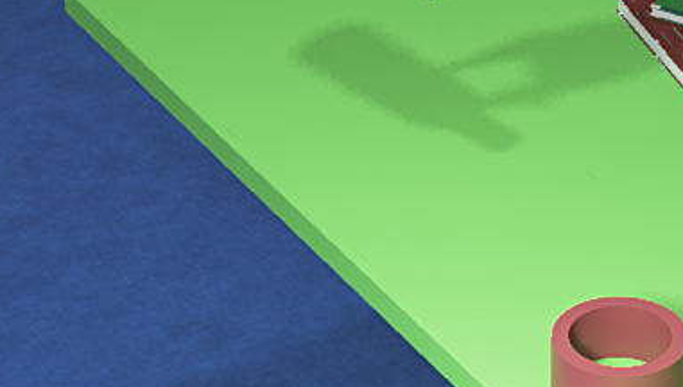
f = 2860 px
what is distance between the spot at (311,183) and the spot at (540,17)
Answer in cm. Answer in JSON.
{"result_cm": 34}

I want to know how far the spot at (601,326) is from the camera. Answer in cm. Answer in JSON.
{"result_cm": 212}

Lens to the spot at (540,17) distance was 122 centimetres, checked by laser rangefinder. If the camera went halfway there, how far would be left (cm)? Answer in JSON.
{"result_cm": 61}

